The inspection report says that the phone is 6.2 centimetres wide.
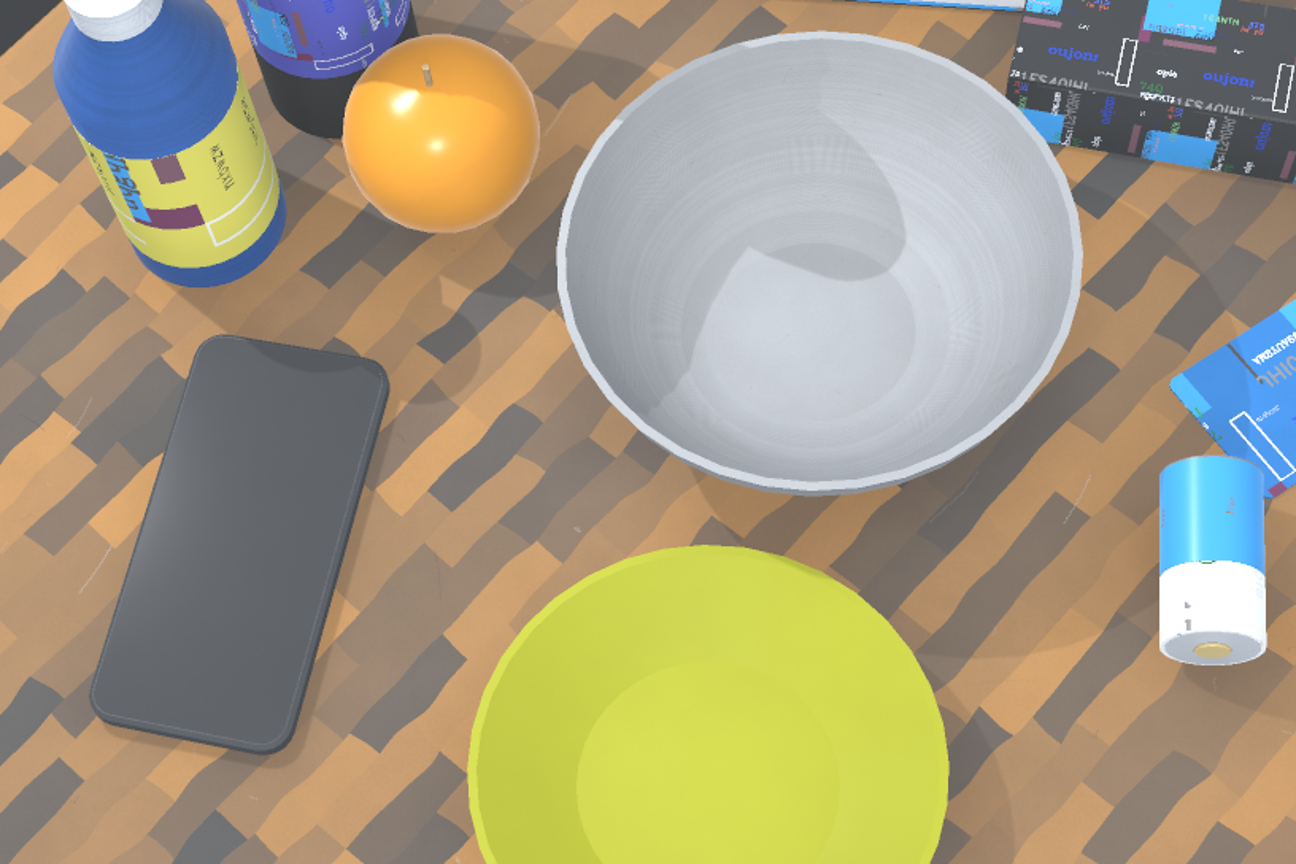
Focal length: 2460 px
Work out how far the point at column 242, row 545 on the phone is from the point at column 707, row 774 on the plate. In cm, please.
15.4 centimetres
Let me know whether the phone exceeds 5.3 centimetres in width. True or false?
True
